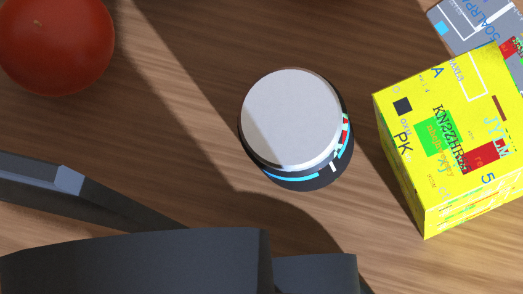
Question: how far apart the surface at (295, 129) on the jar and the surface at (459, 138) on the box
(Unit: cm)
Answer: 13.7 cm

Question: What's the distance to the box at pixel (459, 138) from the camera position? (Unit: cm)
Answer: 74.1 cm

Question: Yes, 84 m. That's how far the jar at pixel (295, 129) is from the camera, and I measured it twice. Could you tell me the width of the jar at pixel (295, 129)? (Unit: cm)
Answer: 6.8 cm

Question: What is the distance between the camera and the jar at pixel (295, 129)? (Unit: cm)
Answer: It looks closer to 83.8 cm, so I'd double-check that 84 m.

